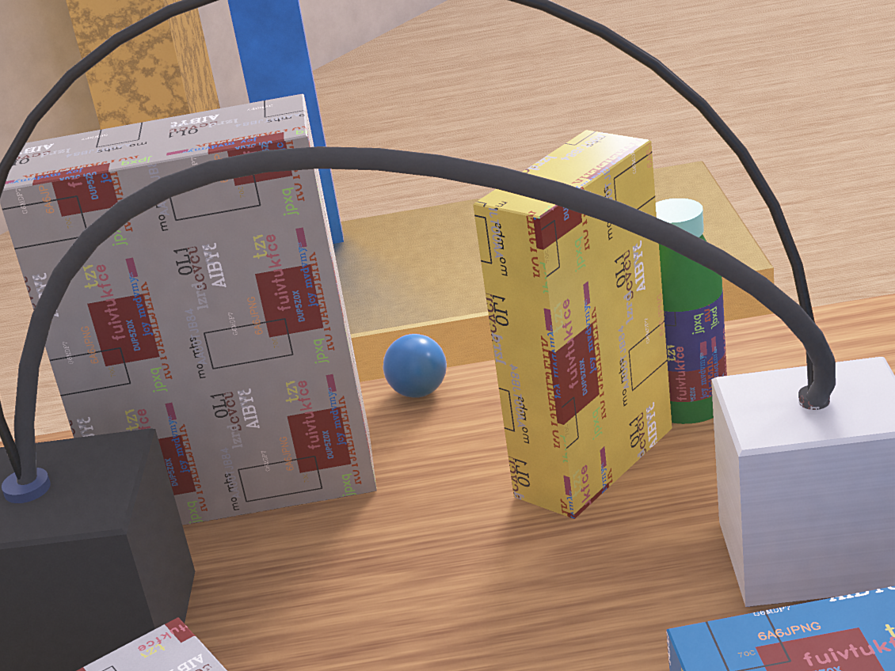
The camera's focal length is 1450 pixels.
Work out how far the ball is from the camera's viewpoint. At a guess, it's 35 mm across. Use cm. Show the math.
Actual size: about 3.8 cm
Edge pixels: (383, 365), (446, 365)
Size in the image = 446 - 383 = 63 px
Distance from the camera = focal length * actual size / size in the image = 1450 * 3.8 / 63 = 87.5 cm
